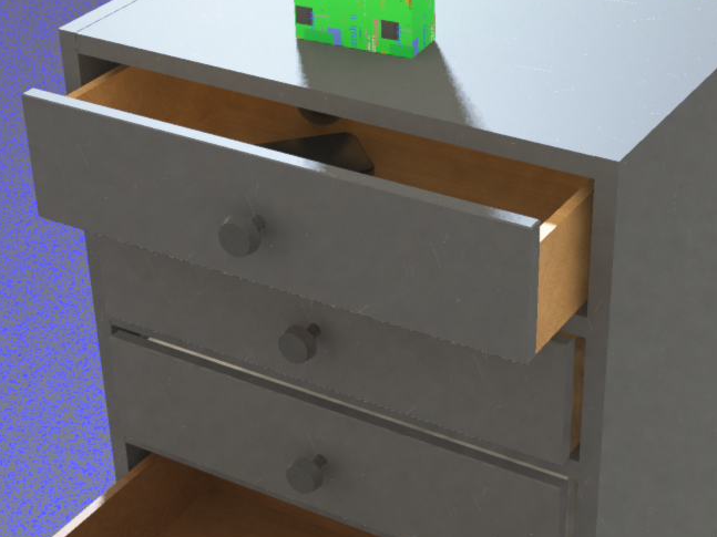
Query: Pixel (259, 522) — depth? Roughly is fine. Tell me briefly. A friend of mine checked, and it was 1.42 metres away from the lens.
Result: 1.42 metres, as you mentioned.
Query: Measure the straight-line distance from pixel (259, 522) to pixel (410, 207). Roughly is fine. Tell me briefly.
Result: It comes to 0.5 metres.
